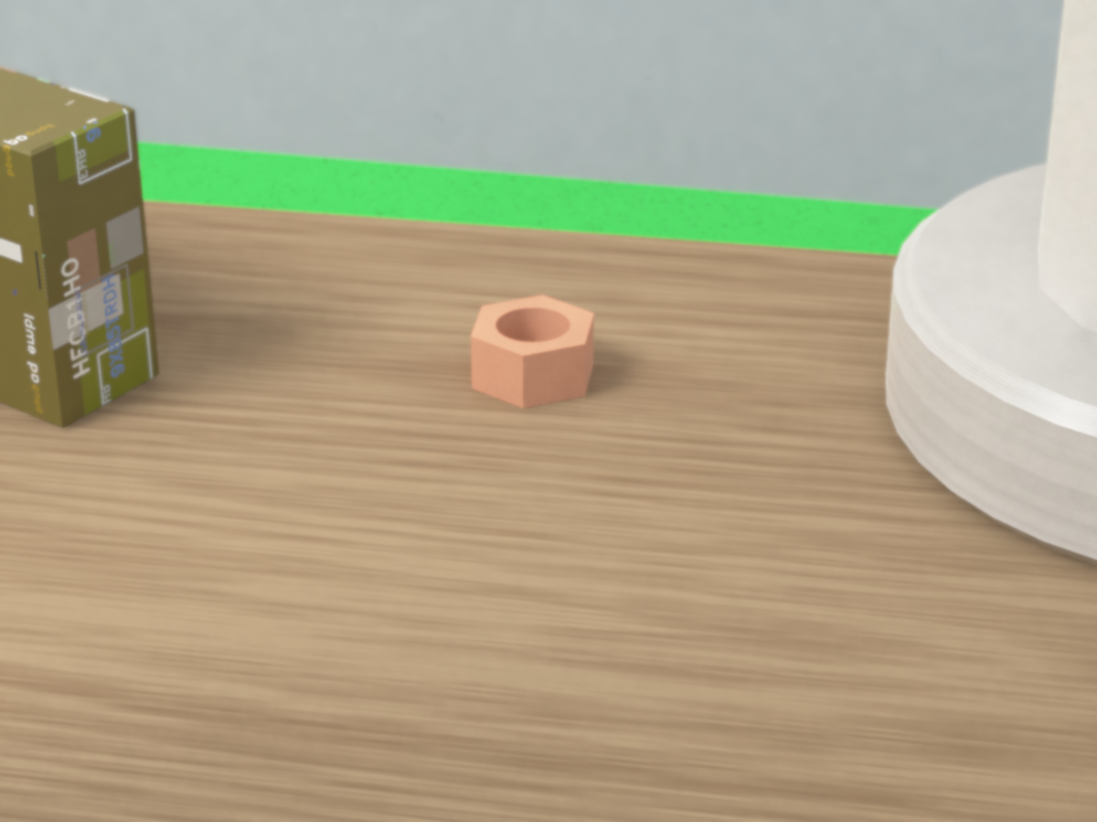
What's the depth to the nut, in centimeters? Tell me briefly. About 54 centimeters from the camera.
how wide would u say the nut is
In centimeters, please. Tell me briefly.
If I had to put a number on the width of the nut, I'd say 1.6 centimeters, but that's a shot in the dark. 2.7 centimeters, roughly.
